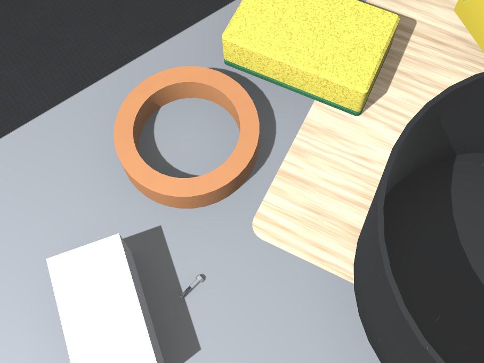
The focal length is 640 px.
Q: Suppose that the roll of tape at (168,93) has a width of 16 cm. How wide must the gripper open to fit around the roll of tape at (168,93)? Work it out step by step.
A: Physical size = 16.0 cm (from the question)
So the width is 16.0 cm.
